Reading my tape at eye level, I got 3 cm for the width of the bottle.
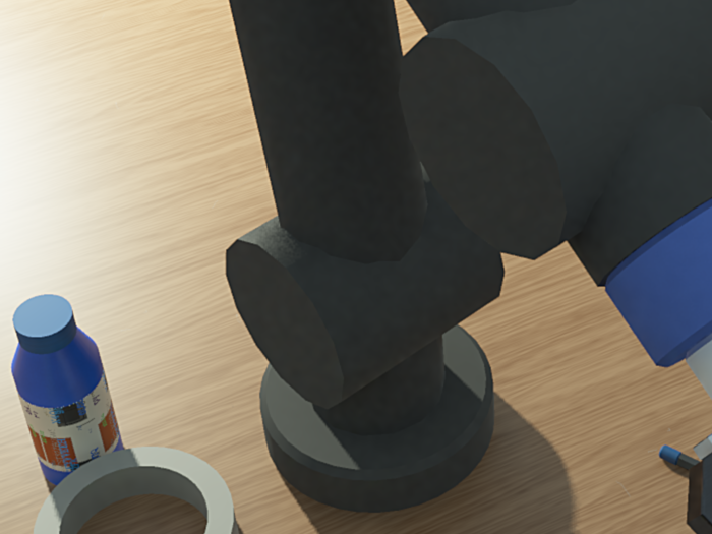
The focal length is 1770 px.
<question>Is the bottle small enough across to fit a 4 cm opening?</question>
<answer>Yes</answer>
